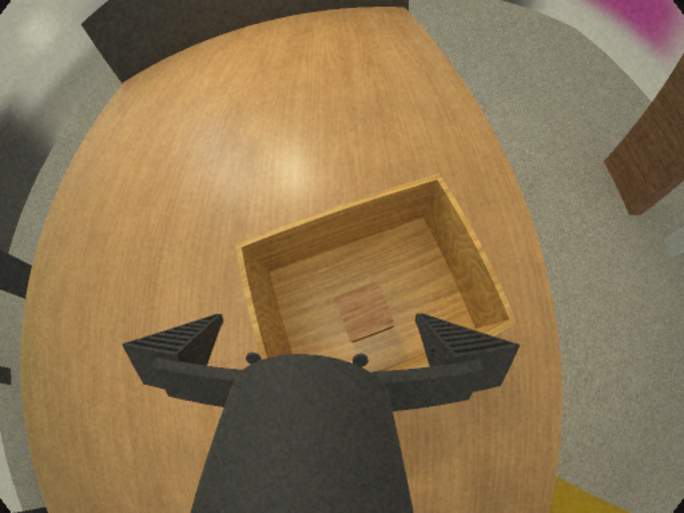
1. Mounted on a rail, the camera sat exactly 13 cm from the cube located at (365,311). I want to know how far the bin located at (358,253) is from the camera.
16.8 cm.
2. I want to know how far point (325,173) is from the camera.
19.6 cm.
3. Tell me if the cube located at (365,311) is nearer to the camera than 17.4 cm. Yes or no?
Yes.
